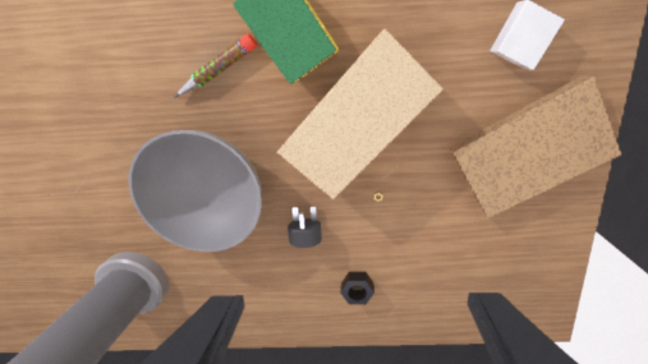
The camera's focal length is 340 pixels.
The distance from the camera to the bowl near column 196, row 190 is 0.431 meters.
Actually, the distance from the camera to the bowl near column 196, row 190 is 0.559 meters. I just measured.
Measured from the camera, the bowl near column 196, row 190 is 0.559 meters away.
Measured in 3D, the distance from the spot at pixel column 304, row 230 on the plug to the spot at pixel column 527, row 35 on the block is 0.395 meters.
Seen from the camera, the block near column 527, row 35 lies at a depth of 0.393 meters.
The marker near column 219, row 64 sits 0.467 meters from the camera.
